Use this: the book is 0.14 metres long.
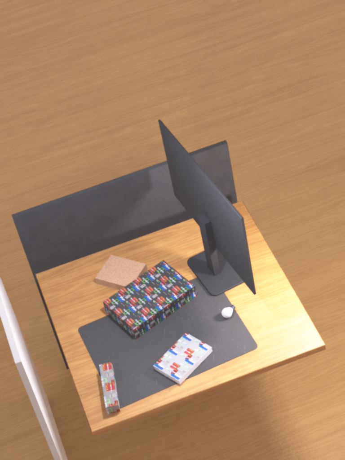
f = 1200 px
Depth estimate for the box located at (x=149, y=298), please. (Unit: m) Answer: The depth is 3.37 metres.
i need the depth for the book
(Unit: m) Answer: The depth is 3.23 metres.
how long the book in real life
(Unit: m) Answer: 0.14 metres.
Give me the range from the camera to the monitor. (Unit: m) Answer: That's 3.27 metres.
